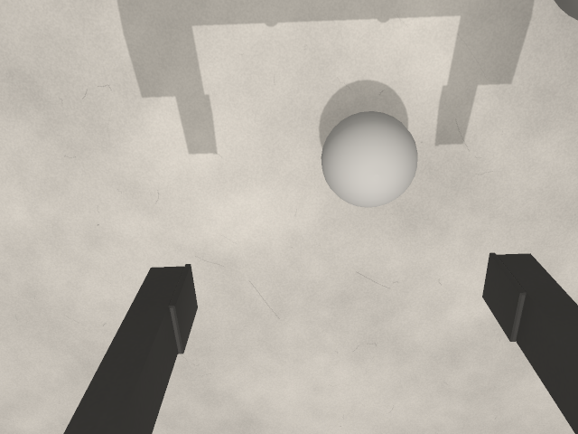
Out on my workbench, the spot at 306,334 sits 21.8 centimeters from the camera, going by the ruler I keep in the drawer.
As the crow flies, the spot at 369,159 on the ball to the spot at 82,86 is 10.8 centimeters.
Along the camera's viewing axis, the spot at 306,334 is 21.8 centimeters out.
